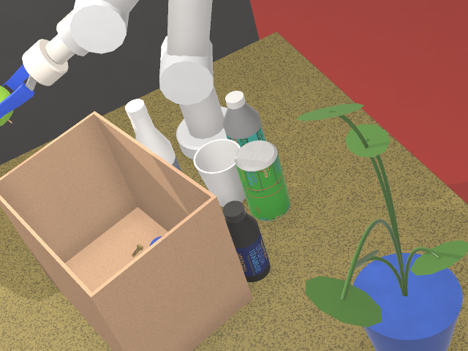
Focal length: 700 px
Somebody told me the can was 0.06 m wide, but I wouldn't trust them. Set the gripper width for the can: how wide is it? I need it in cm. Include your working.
Depth ≈ 106.6 cm
Endpoints: (243, 186), (283, 174)
Size in the image = √((283 − 243)² + (186 − 174)²) = 42 px
Actual size = depth × size in the image ÷ focal length = 106.6 × 42 ÷ 700 = 6.4 cm
